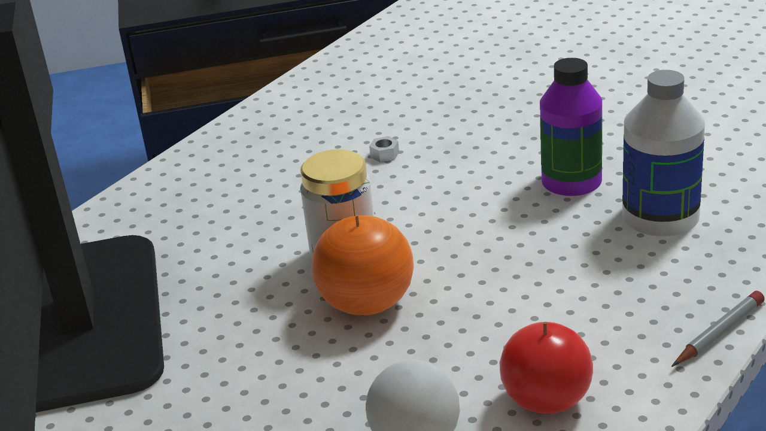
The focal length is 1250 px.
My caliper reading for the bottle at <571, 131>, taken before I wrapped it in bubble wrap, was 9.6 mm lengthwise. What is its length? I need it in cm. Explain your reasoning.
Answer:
9.6 mm can't be right, so I'll go by the picture.
Distance from the camera ~ 113.8 cm
Opposite edges: (571, 57), (571, 195)
Size in pixels = 195 - 57 = 138 px
Real size = distance from the camera * size in pixels / focal length = 113.8 * 138 / 1250 = 12.6 cm
